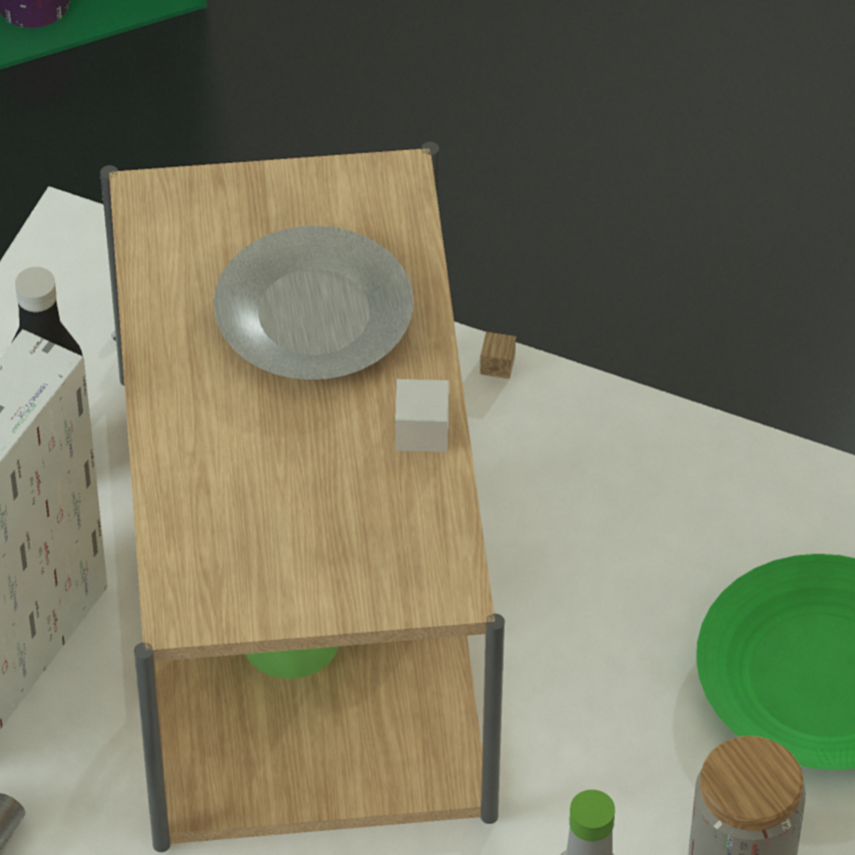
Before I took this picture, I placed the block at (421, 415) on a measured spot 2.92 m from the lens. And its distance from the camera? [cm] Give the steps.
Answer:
Depth: about 292.0 cm, as given
So the depth is 292.0 cm.
